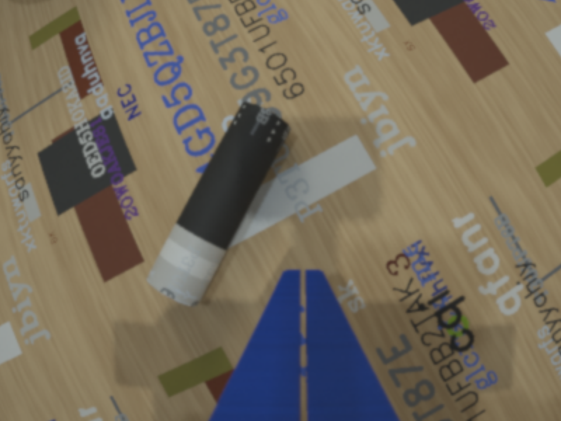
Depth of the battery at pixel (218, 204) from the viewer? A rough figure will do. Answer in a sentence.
The battery at pixel (218, 204) is at a depth of 0.14 m.

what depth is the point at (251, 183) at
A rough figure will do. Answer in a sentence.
The point at (251, 183) is at a depth of 0.14 m.

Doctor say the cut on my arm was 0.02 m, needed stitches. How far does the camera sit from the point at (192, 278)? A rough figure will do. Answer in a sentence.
Seen from the camera, the point at (192, 278) lies at a depth of 0.14 m.

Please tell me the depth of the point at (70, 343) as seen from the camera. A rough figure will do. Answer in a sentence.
Seen from the camera, the point at (70, 343) lies at a depth of 0.16 m.

